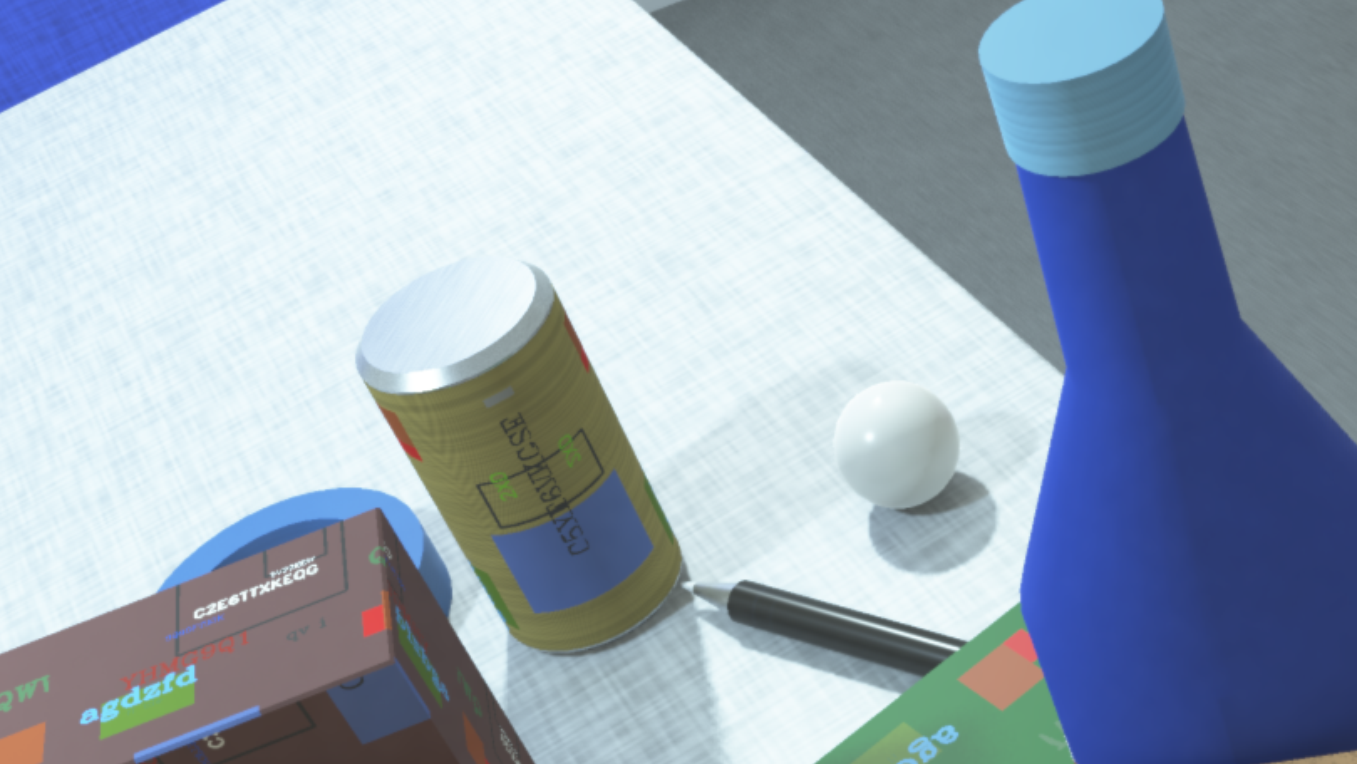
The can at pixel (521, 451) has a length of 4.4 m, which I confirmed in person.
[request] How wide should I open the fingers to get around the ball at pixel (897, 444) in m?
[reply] approximately 0.041 m
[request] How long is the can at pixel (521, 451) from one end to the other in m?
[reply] That 4.4 m doesn't fit this picture. I'd estimate 0.133 m.
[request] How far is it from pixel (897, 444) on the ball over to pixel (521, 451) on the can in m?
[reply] approximately 0.122 m
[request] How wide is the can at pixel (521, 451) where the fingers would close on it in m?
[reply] approximately 0.065 m
